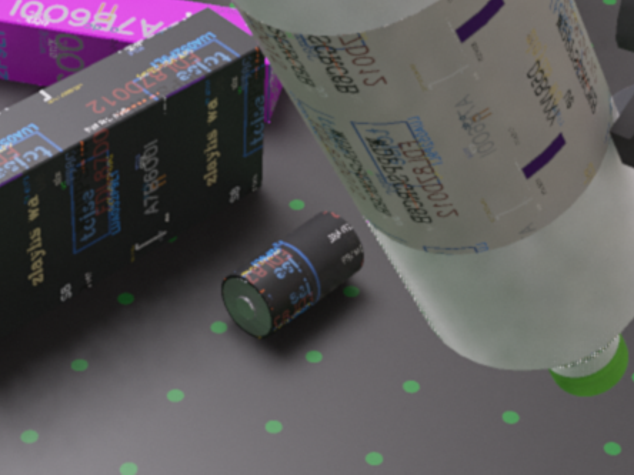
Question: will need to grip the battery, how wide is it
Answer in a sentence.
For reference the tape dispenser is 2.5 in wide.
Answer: Measured across, the battery comes to 1.3 in.

